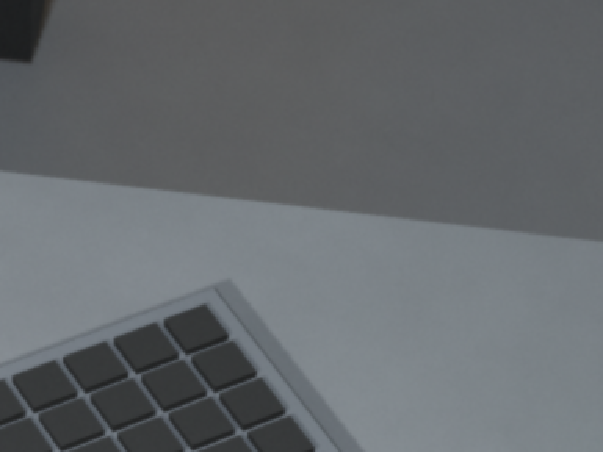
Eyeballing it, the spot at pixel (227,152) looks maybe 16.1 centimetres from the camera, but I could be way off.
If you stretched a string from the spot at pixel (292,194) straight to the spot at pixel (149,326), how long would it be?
Roughly 96.4 centimetres

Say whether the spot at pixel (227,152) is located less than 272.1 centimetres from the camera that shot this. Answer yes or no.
Yes

